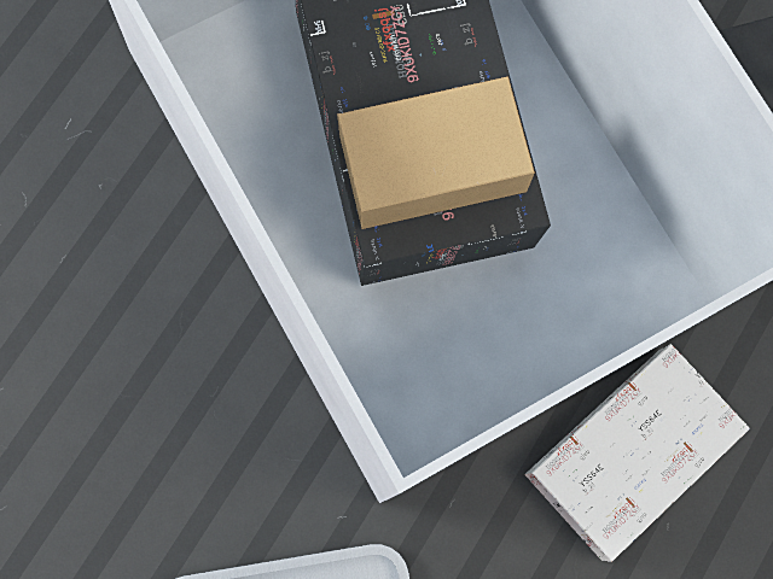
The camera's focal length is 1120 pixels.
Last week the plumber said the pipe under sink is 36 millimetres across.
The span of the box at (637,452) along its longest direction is 144 millimetres.
